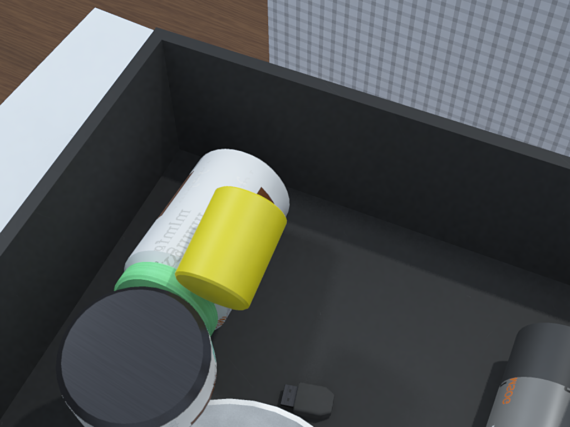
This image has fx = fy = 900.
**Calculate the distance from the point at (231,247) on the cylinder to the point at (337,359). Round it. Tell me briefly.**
I get 0.14 m.

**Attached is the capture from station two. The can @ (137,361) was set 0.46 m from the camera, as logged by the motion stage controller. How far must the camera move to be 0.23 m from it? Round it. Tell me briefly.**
That would be 0.23 m.

